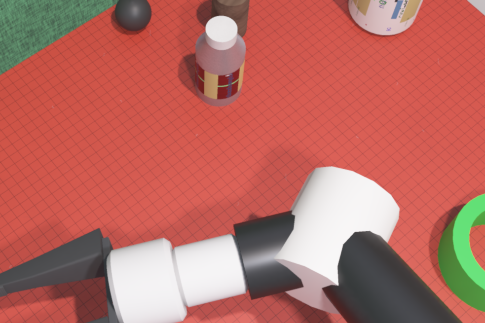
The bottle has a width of 48 mm.
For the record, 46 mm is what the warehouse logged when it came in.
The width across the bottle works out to 46 mm.
